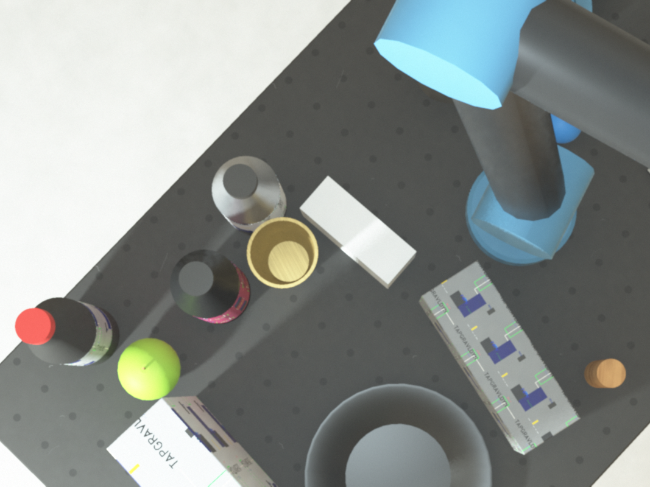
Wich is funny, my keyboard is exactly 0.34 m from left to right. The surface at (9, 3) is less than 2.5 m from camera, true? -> Yes
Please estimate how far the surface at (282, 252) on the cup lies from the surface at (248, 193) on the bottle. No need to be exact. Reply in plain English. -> It's about 0.2 m.
